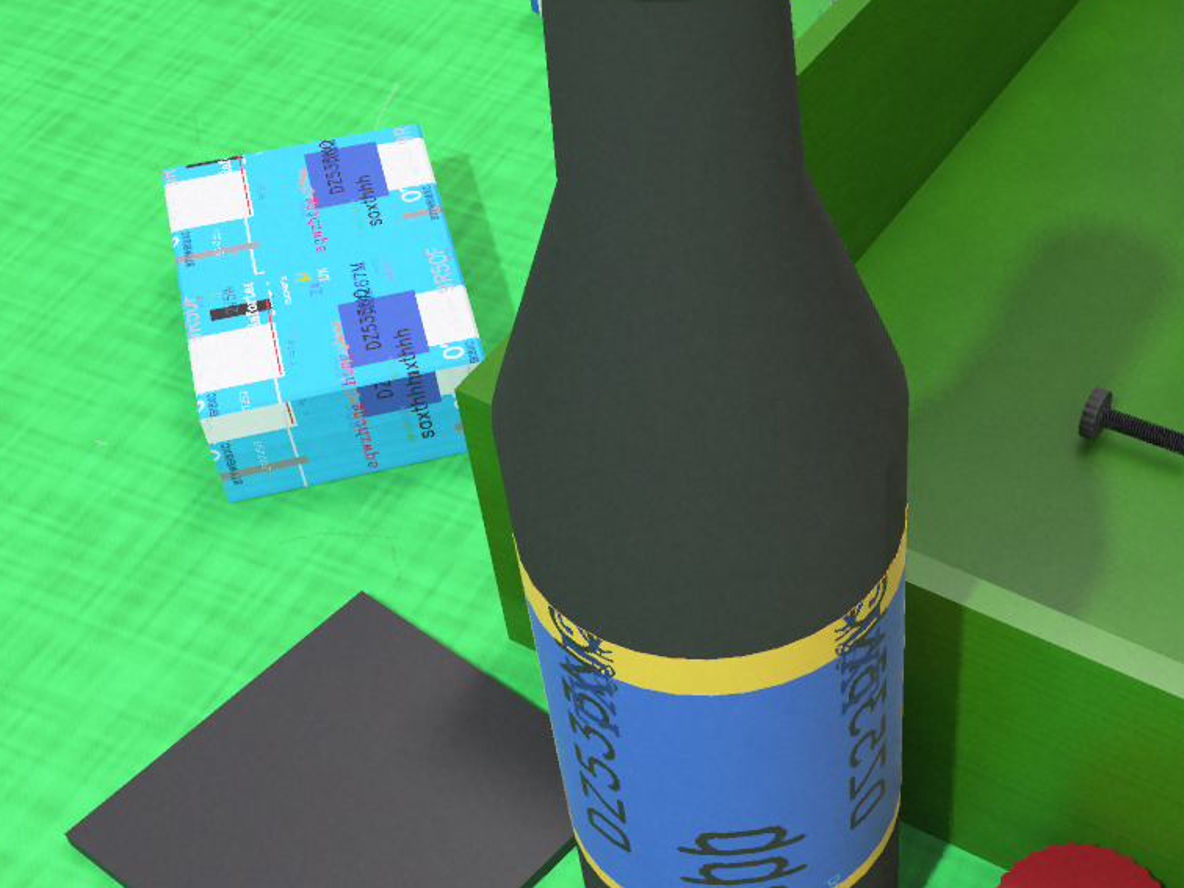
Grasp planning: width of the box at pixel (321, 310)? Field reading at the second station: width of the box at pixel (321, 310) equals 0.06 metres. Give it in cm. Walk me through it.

Actual span = 6.0 cm (as stated)
No estimate is needed, so the answer is 6.0 cm.
